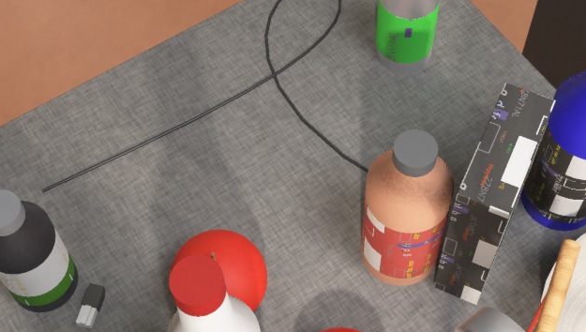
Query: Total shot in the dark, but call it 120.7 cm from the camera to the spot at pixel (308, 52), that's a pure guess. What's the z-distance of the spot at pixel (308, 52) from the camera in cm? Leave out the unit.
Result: 88.9
